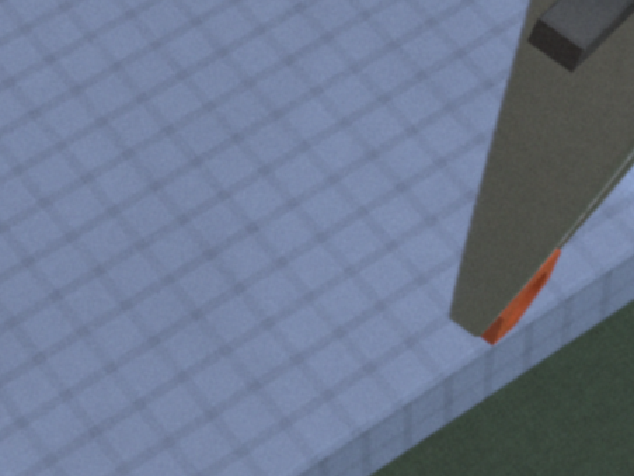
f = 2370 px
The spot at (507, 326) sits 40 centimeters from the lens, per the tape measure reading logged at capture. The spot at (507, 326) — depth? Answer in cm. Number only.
40
